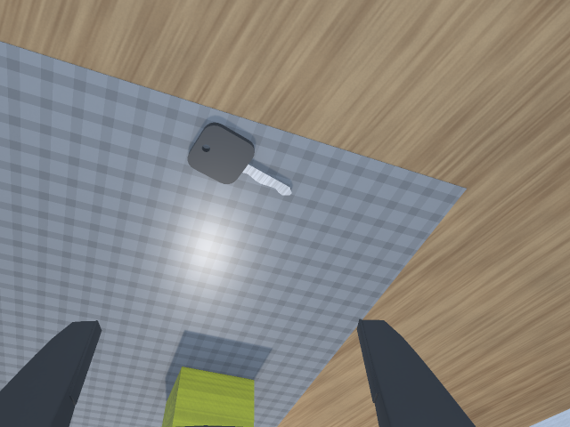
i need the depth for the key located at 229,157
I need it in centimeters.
19.7 cm from the camera.
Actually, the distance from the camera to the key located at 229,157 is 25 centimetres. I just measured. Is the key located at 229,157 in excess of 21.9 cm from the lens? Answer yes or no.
Yes
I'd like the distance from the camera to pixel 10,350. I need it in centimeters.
That's 36.8 cm.
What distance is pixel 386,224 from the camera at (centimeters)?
29.5 cm from the camera.
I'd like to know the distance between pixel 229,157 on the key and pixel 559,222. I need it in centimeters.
I get 23.5 cm.
